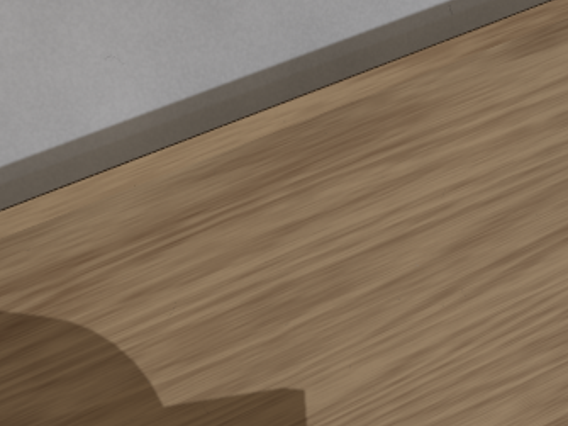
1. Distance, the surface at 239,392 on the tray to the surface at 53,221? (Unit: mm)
53
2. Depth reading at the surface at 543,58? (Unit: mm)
154
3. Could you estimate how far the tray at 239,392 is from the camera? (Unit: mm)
148
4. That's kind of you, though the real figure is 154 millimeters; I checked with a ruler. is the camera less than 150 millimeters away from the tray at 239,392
no
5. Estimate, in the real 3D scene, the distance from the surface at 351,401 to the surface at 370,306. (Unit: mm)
23
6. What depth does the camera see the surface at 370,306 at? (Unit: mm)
158
